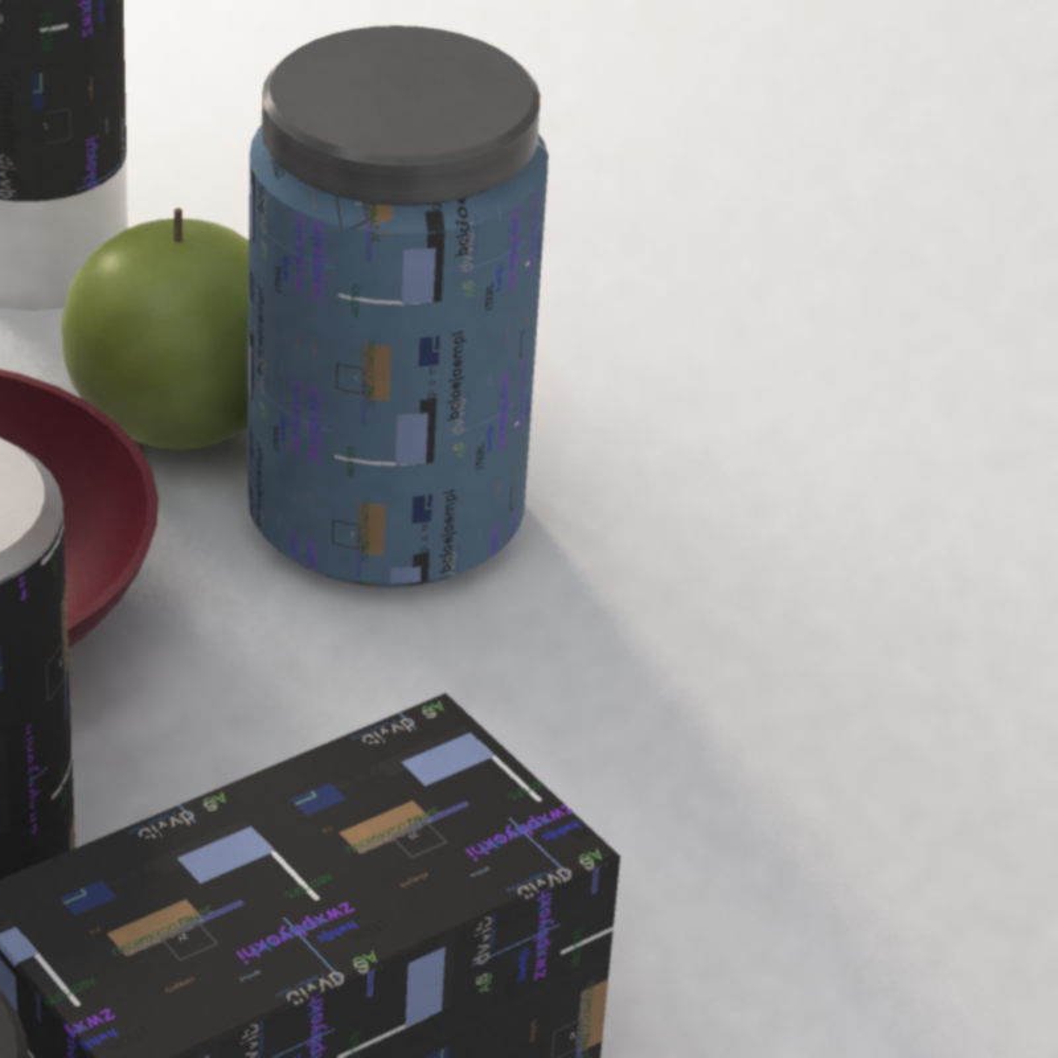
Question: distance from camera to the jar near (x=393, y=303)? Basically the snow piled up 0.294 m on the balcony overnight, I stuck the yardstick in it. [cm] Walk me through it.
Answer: Actual size: about 7.8 cm
Edge pixels: (249, 305), (537, 307)
Apparent size = sqrt((537 - 249)^2 + (307 - 305)^2) = 288 px
Focal length: about 3260 px
Depth = focal length * actual size / apparent size = 3260 * 7.8 / 288 = 88.3 cm
